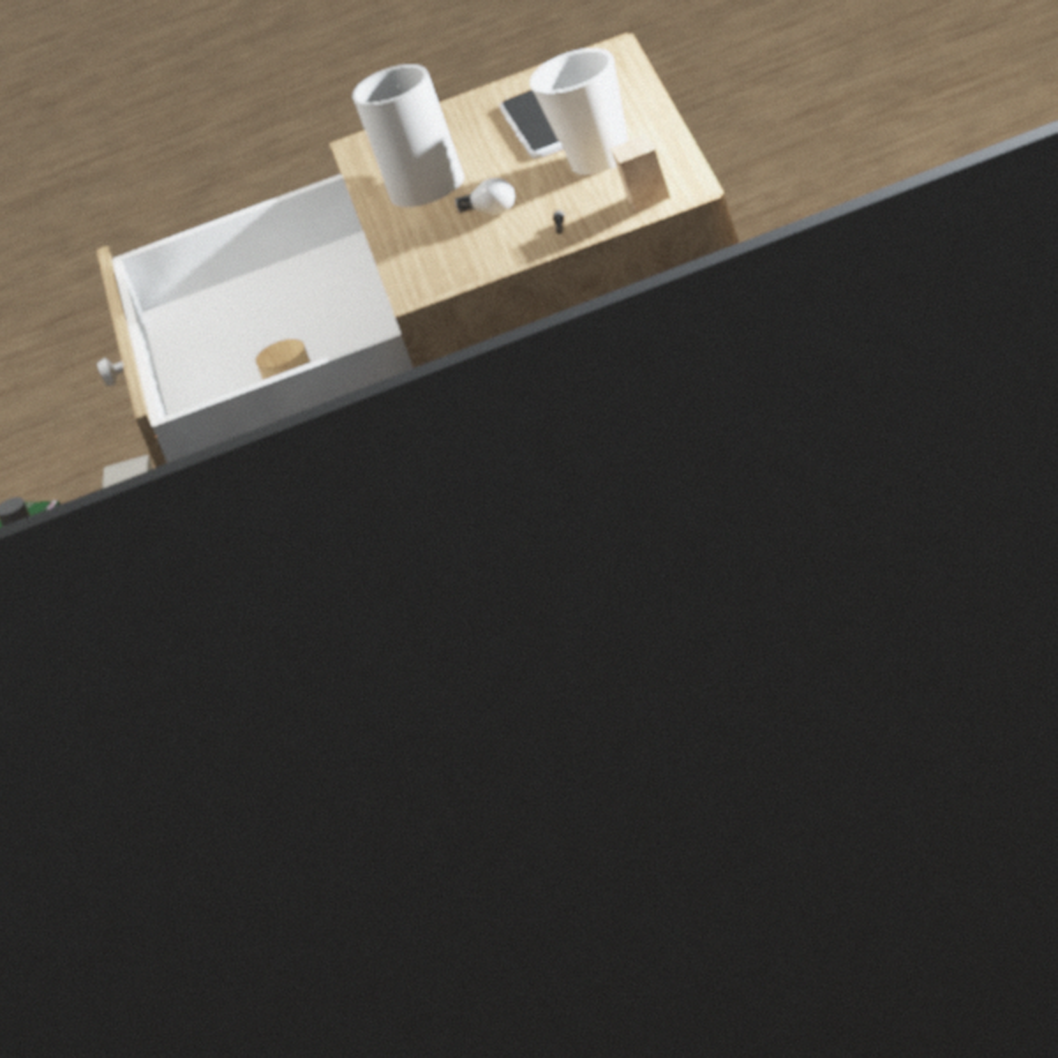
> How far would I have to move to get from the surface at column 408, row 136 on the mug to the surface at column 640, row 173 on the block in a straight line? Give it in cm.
26
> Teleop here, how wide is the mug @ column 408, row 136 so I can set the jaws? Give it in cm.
7
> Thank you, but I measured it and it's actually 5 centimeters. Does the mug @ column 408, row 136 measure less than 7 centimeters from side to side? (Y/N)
Y
